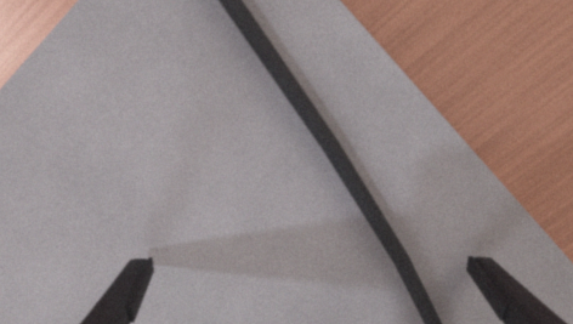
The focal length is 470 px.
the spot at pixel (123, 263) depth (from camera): 0.123 m
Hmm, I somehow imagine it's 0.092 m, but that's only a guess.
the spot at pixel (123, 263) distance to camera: 0.123 m
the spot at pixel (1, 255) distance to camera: 0.122 m
